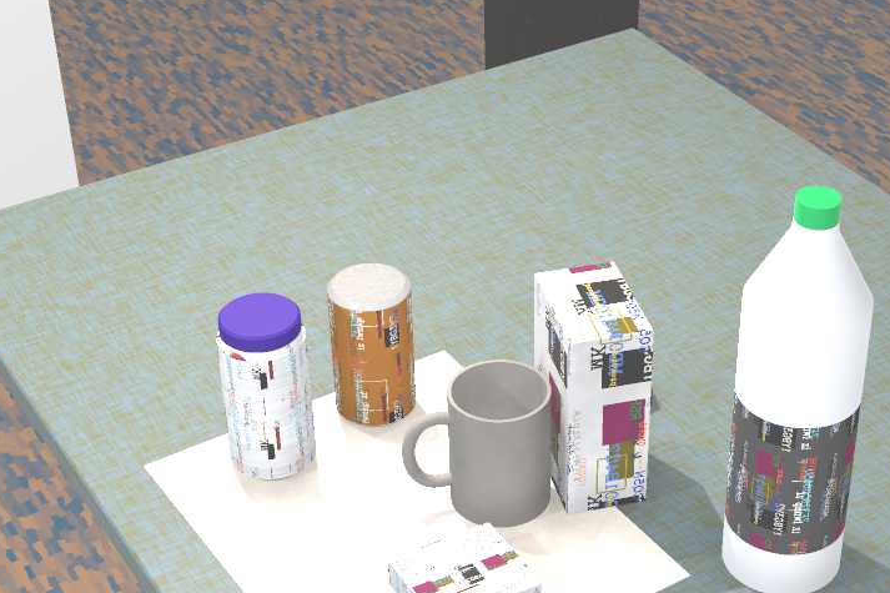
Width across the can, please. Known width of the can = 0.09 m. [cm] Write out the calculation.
Physical size ≈ 9.0 cm (as stated)
So the width is 9.0 cm.
